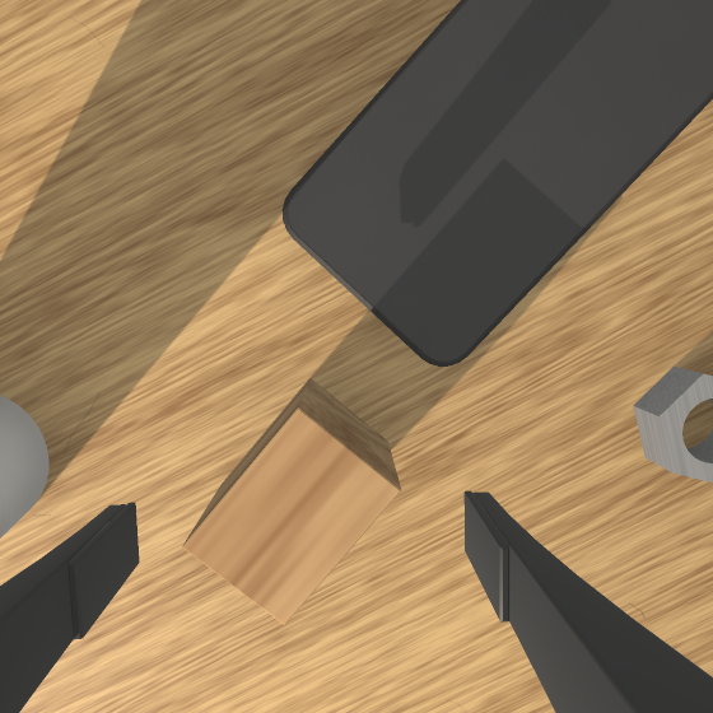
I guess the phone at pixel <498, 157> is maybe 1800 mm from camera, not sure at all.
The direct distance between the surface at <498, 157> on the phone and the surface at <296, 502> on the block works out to 118 mm.
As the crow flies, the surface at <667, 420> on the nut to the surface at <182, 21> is 193 mm.
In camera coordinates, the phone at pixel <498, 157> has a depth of 183 mm.
